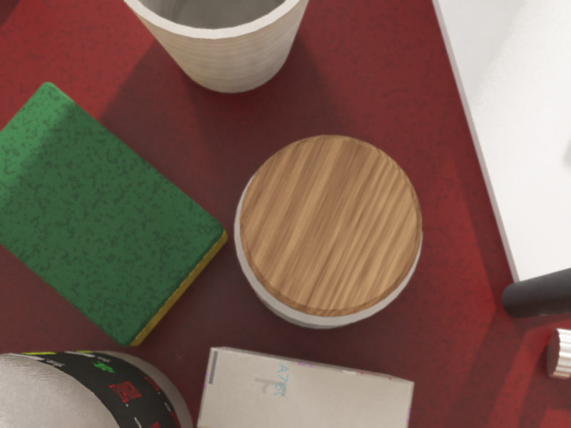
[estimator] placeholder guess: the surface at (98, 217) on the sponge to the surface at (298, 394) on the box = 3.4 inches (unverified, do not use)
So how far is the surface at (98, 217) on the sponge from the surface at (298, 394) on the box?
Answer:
4.5 inches
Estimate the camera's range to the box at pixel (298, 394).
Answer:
12.4 inches
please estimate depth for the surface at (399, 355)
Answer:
15.7 inches
